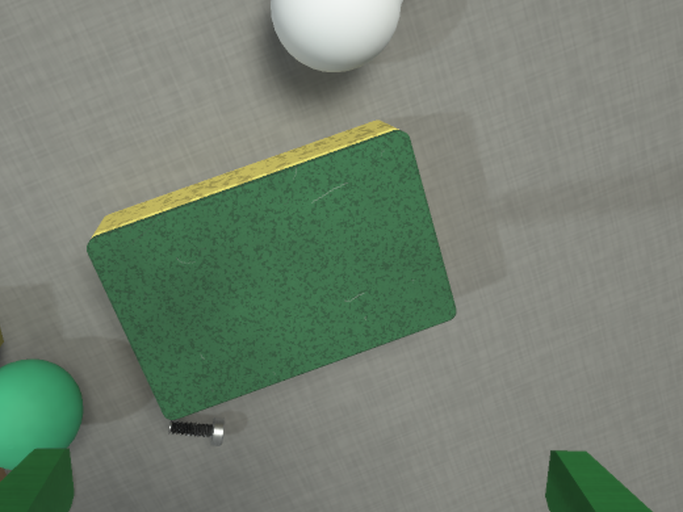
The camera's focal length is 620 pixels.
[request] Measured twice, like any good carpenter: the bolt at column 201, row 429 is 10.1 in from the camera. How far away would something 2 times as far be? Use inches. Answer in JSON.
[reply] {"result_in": 20.2}
